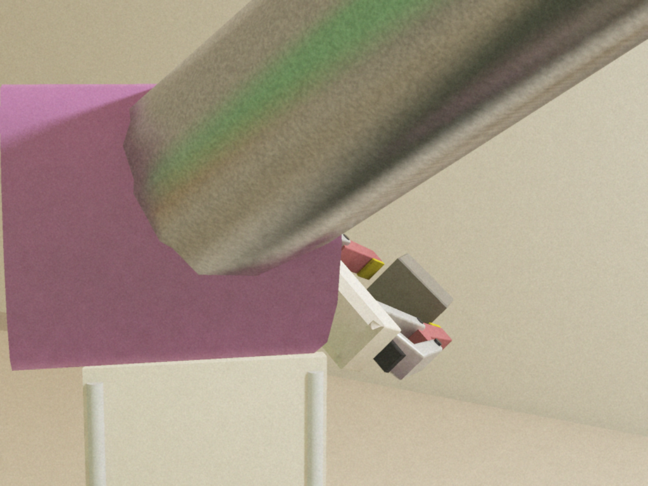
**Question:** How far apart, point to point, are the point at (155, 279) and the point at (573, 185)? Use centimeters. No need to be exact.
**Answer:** 394 cm.

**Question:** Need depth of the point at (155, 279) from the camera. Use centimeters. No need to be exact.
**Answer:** 39 cm.

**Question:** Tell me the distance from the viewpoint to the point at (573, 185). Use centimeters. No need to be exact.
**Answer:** 421 cm.

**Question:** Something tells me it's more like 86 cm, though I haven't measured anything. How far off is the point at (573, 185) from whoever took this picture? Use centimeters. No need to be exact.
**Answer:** 421 cm.

